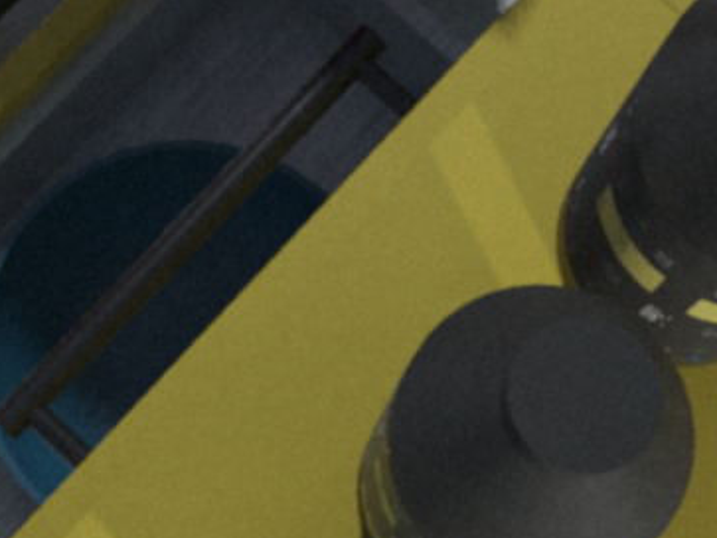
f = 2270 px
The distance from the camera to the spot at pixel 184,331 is 837 millimeters.
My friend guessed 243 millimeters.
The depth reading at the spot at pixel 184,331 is 837 millimeters.
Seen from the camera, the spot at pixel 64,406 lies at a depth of 822 millimeters.
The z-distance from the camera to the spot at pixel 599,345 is 442 millimeters.
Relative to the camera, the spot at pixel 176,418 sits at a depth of 622 millimeters.
